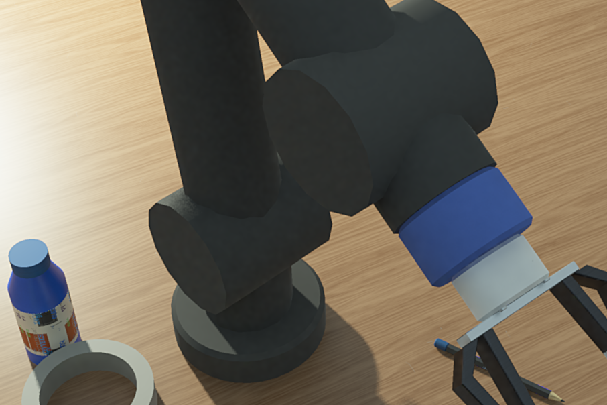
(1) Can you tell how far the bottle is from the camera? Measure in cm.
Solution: 90.4 centimeters
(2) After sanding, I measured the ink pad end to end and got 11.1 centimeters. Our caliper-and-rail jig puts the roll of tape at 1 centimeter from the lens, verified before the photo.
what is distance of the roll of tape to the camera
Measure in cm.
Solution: I think there's been a mix-up: it looks like 94.4 centimeters, not 1 centimeter.
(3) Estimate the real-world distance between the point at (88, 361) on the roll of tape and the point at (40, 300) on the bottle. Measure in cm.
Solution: 7.3 centimeters
